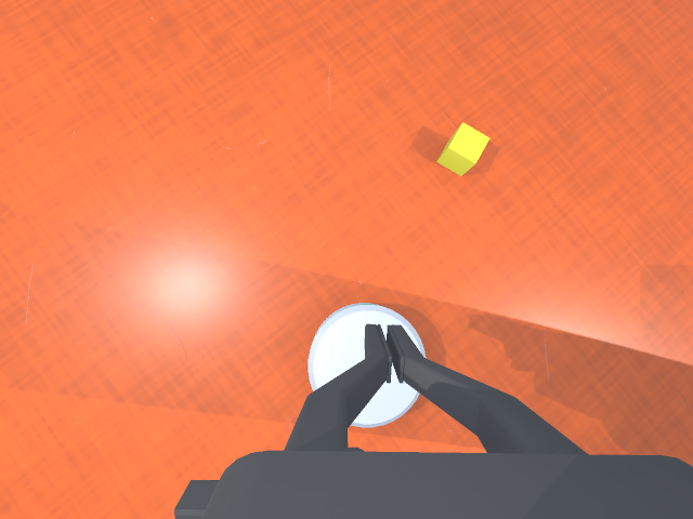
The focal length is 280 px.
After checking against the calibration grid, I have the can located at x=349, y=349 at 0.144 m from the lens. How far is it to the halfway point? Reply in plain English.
That comes to 0.072 m.
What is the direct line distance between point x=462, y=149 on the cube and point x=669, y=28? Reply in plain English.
Straight-line distance, point x=462, y=149 on the cube to point x=669, y=28: 0.2 m.
